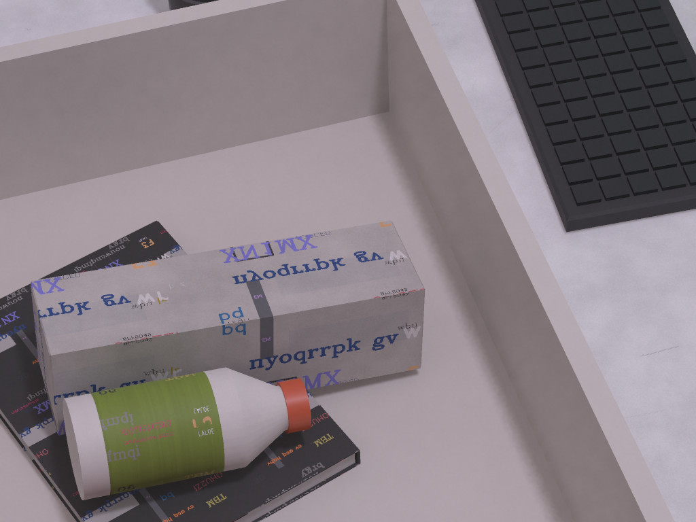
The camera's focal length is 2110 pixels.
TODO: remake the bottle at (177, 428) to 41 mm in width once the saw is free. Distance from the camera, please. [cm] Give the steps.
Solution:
Real span ≈ 5.8 cm
Endpoints: (178, 376), (199, 476)
Span in the image = √((199 - 178)² + (476 - 376)²) = 102 px
Distance from the camera = focal length × real span / span in the image = 2110 × 5.8 / 102 = 120.0 cm
